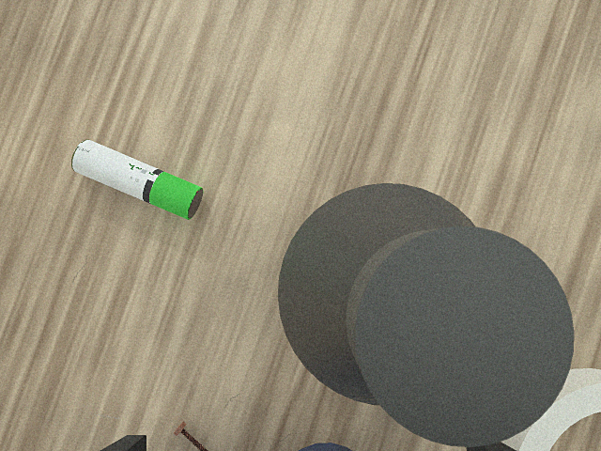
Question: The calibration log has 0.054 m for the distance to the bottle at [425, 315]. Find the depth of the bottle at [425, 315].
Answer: The camera sees the bottle at [425, 315] at a depth of 0.054 m.

